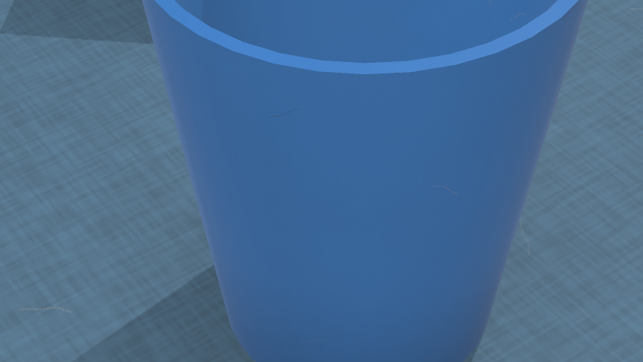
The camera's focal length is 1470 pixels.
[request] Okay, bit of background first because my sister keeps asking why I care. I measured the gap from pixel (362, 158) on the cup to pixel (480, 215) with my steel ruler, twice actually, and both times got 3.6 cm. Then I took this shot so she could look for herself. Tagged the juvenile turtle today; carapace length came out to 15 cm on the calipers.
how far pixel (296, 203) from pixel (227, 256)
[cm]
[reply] 3.7 centimetres
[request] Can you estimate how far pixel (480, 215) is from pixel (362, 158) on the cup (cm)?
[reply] 3.6 centimetres
